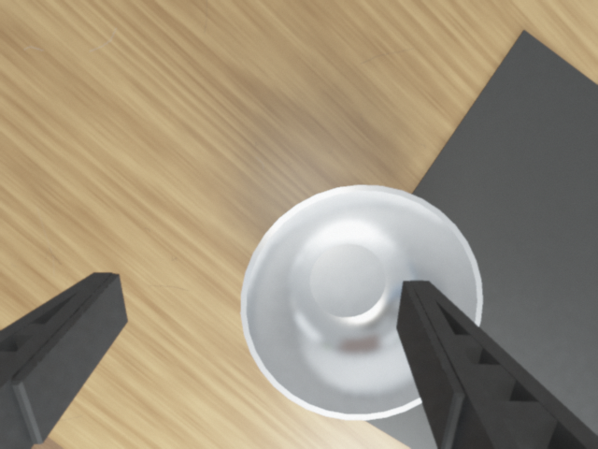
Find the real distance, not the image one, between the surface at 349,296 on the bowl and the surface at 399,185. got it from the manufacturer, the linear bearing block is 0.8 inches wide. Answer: roughly 3.3 inches
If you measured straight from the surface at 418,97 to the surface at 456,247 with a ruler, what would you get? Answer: roughly 4.1 inches
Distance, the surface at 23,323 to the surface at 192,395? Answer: roughly 8.9 inches
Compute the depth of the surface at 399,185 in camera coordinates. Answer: roughly 10.2 inches
